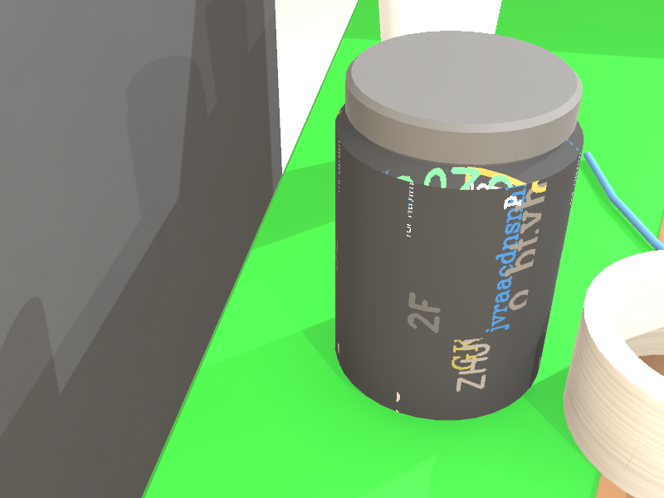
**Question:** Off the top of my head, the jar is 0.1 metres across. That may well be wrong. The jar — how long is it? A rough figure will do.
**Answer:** 0.15 metres

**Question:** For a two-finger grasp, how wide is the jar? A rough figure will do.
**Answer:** 0.08 metres

